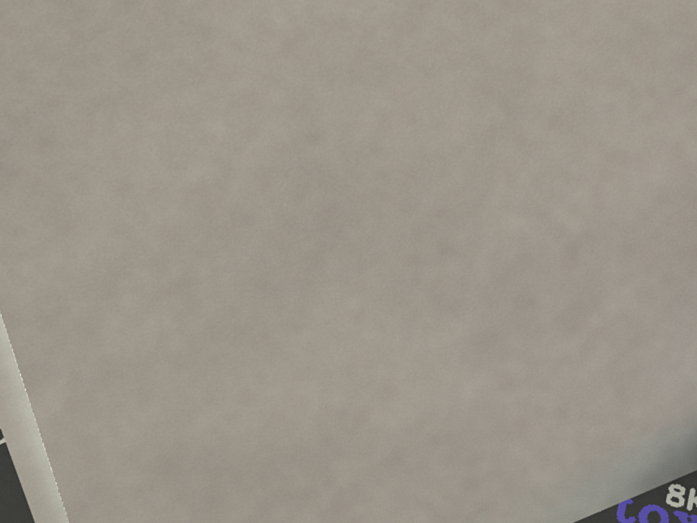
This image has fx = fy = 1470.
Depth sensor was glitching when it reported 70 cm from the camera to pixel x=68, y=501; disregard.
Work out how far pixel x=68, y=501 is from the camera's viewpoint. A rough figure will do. 38 cm
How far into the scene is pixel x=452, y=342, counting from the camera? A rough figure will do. 40 cm
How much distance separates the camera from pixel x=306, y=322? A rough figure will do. 36 cm
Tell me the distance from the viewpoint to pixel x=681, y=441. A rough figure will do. 51 cm
